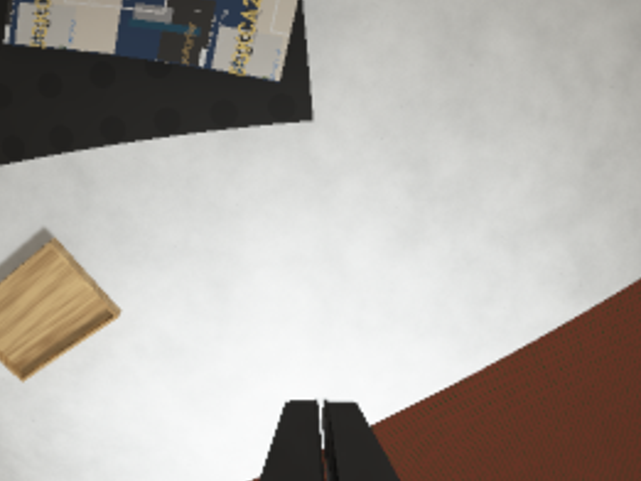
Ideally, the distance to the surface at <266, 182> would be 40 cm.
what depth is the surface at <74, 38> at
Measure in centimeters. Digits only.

38.4

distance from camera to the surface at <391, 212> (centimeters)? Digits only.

48.6

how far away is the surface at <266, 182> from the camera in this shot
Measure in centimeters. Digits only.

46.5

